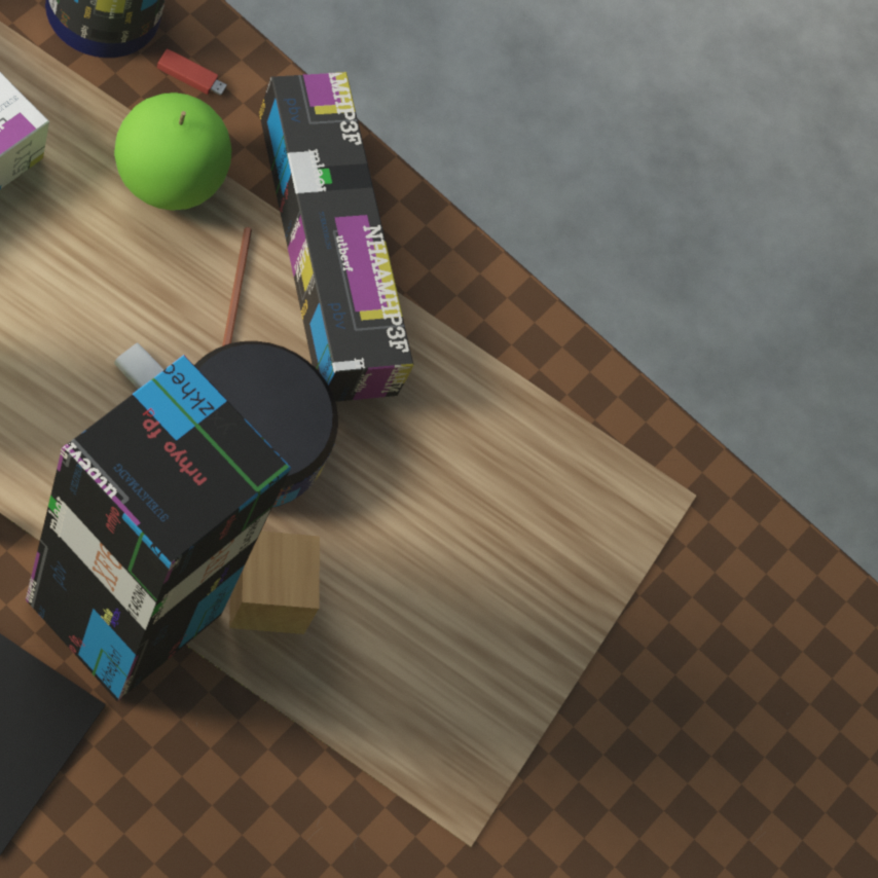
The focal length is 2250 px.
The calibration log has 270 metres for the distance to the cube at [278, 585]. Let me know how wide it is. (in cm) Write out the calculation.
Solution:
270 metres can't be right, so I'll go by the picture.
Depth ≈ 112.3 cm
Opposite edges: (239, 579), (319, 585)
Span in the image = √((319 - 239)² + (585 - 579)²) = 80 px
True span = depth · span in the image / focal length = 112.3 · 80 / 2250 = 4.0 cm
